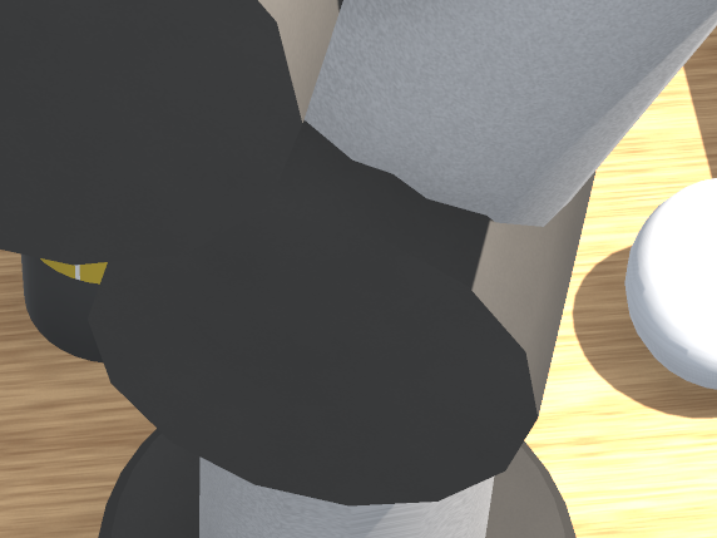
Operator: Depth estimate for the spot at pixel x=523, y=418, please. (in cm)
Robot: ~62.9 centimetres
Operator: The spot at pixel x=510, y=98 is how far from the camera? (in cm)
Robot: ~57.4 centimetres
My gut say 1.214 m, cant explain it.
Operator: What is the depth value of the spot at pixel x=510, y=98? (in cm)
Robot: ~57.4 centimetres
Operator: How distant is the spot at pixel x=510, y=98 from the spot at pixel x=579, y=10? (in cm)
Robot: ~3.1 centimetres
